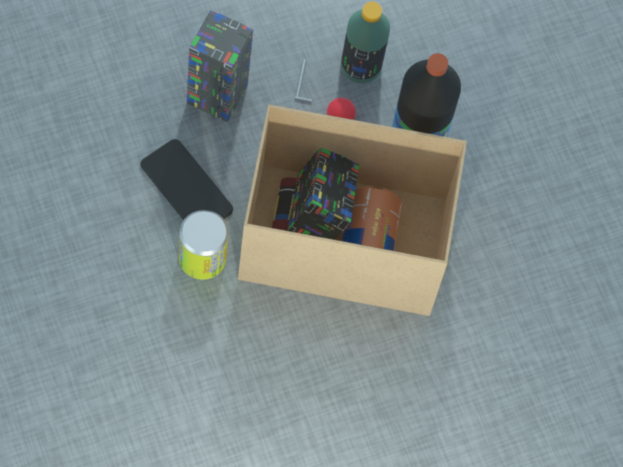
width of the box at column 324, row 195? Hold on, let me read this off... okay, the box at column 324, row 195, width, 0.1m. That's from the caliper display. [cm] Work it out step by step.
Physical size ≈ 10.0 cm (your figure)
No estimate is needed, so the answer is 10.0 cm.
